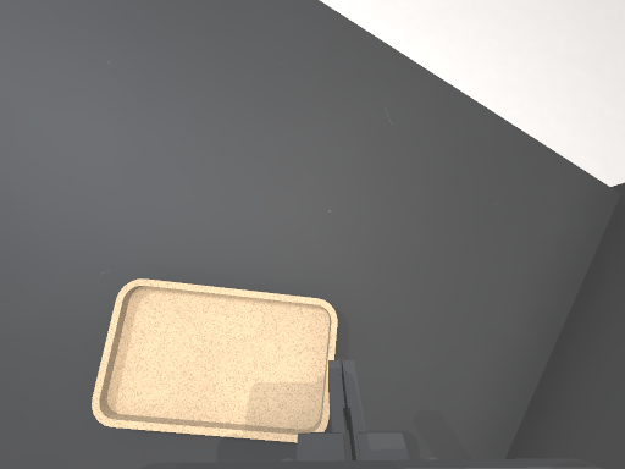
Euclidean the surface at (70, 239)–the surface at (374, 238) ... 7.8 inches.
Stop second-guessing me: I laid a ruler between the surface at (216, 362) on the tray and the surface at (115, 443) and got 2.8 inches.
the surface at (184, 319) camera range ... 7.2 inches.
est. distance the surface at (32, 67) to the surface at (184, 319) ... 8.4 inches.
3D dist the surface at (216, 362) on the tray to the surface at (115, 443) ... 2.8 inches.
